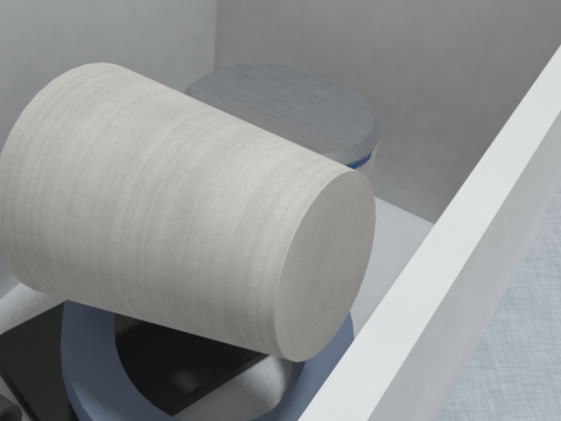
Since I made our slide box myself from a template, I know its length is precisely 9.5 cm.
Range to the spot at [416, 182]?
About 41.6 cm
